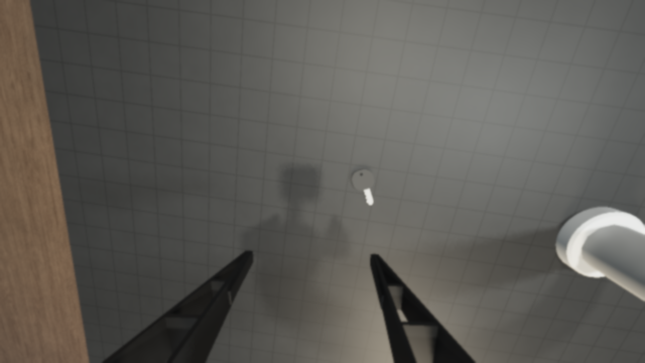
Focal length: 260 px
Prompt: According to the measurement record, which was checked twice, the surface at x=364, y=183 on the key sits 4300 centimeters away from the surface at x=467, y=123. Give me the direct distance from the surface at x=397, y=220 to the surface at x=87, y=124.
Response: approximately 42.5 centimeters

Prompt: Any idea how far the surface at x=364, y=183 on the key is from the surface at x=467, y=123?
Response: Roughly 14 centimeters. The 4300 centimeters figure must have the wrong number or unit.

